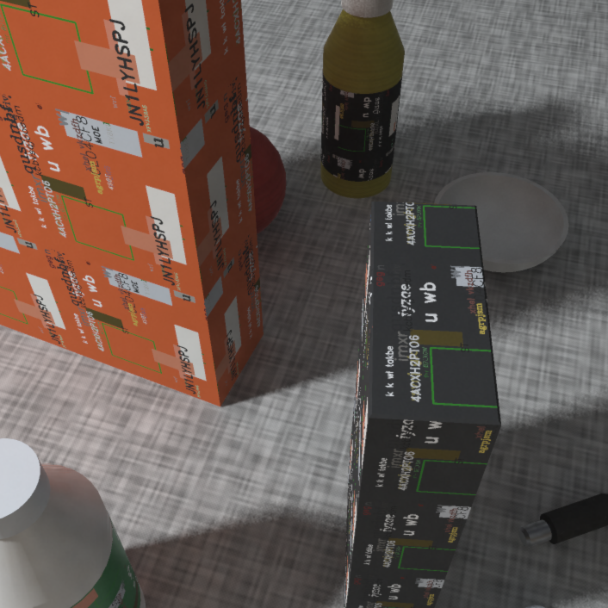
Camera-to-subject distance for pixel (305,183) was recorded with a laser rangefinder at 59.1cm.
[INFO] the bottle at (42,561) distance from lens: 27.9cm
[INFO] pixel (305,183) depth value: 59.1cm
